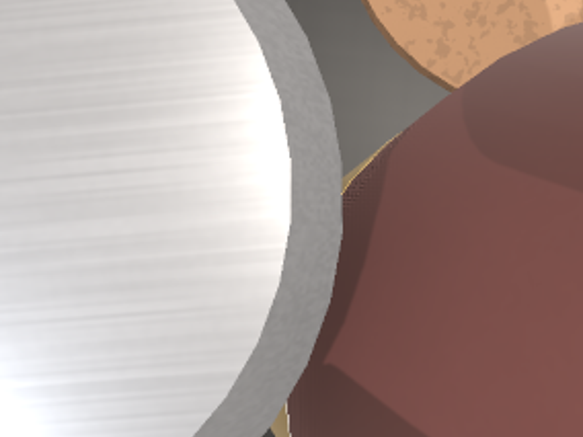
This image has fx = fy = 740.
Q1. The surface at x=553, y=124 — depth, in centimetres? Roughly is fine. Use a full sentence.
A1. The distance between the lens and the surface at x=553, y=124 is 5 cm.

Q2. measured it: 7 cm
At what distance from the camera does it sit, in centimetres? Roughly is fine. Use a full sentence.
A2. Measured from the camera, the surface at x=553, y=124 is 7 cm away.

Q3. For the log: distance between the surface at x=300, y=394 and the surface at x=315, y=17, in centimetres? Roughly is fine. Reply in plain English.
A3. Straight-line distance, the surface at x=300, y=394 to the surface at x=315, y=17: 19 cm.

